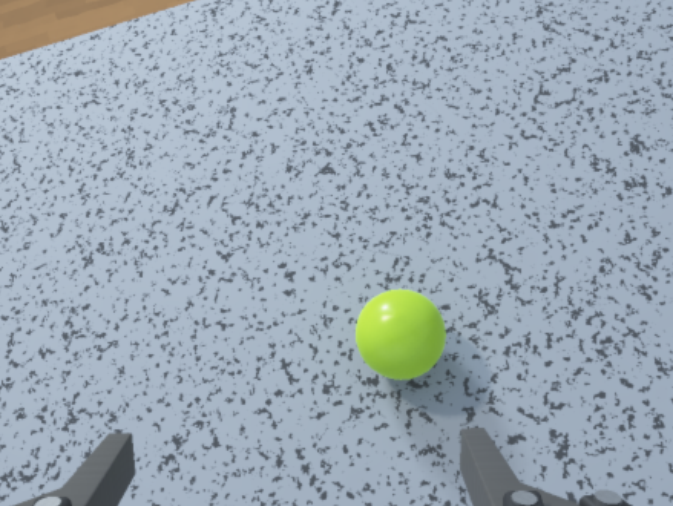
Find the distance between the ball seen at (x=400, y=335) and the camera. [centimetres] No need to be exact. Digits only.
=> 29
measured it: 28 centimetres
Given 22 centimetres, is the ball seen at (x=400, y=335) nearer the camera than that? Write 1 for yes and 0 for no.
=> 0
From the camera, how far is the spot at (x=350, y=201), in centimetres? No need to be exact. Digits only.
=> 37
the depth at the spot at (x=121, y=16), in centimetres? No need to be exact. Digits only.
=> 177
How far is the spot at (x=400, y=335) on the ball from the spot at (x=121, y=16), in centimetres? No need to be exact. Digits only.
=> 174
